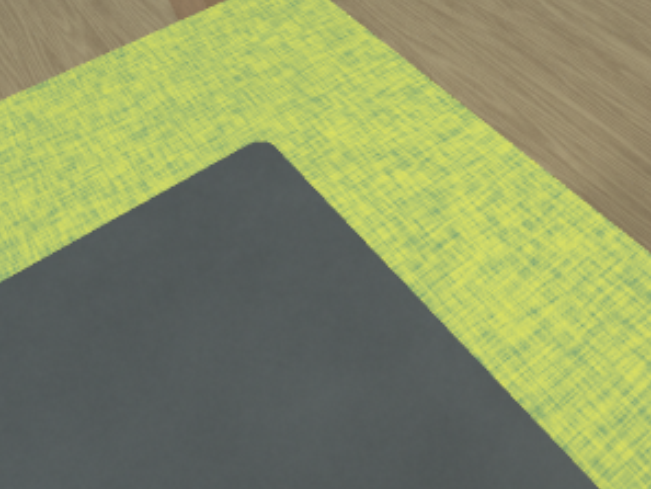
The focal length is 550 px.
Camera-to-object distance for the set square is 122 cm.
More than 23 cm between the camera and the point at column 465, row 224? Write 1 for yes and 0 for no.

1

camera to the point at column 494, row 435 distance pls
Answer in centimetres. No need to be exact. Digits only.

23

